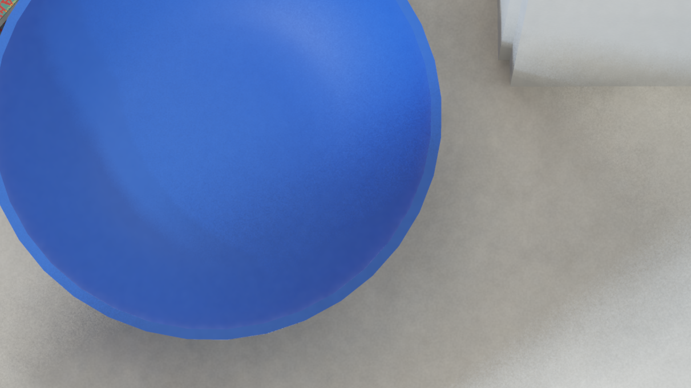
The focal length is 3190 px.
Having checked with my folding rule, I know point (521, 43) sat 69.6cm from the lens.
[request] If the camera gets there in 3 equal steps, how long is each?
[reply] 23.2cm
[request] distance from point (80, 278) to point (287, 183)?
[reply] 5.5cm
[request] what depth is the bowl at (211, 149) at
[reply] 72.5cm
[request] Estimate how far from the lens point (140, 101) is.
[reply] 72.7cm
